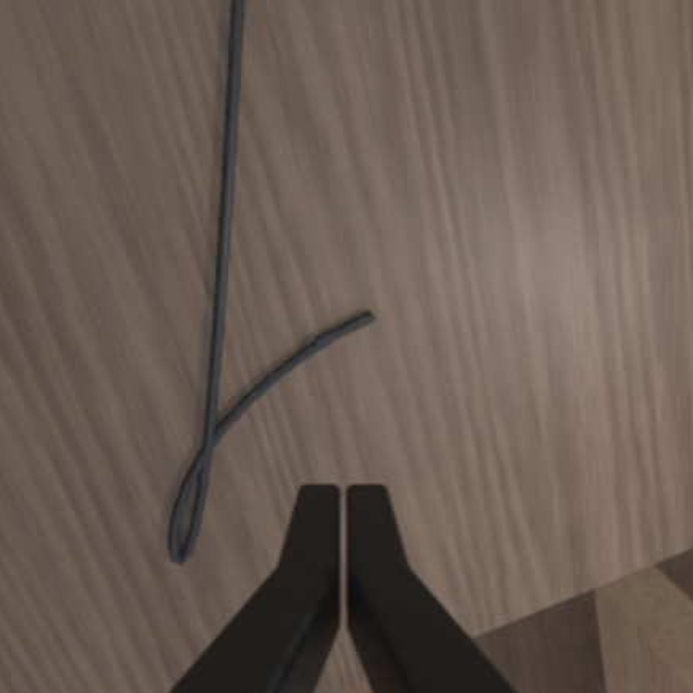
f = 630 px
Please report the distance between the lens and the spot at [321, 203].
35.3 centimetres

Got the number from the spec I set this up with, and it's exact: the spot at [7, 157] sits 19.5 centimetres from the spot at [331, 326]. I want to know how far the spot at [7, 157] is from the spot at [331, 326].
19.5 centimetres

